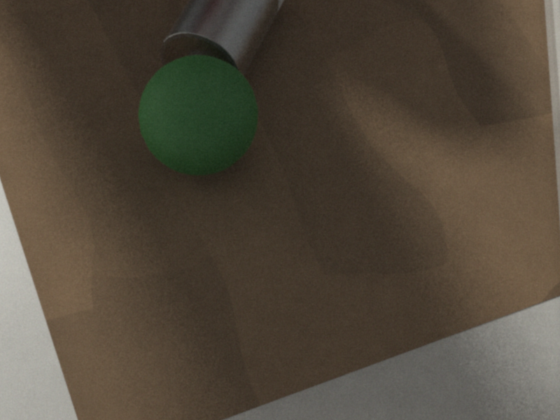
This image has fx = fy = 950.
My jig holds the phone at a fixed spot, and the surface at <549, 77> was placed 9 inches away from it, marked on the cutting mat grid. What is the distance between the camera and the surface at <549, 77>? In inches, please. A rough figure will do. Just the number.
9
